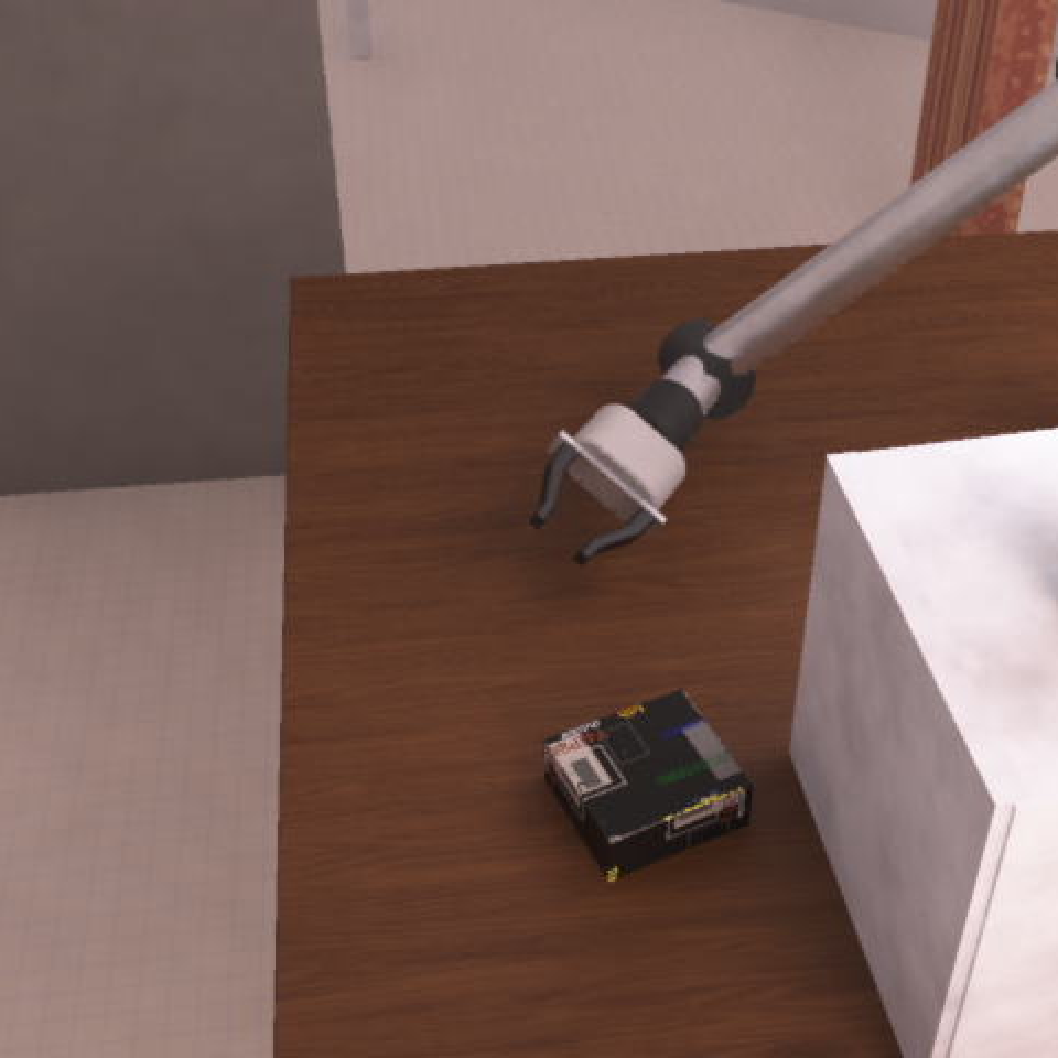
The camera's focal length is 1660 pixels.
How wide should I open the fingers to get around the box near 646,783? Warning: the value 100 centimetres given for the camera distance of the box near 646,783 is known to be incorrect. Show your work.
Distance ≈ 109.0 cm
Endpoints: (567, 814), (724, 750)
Size in pixels = √((724 − 567)² + (814 − 750)²) = 170 px
True size = distance × size in pixels / focal length = 109.0 × 170 / 1660 = 11.2 cm
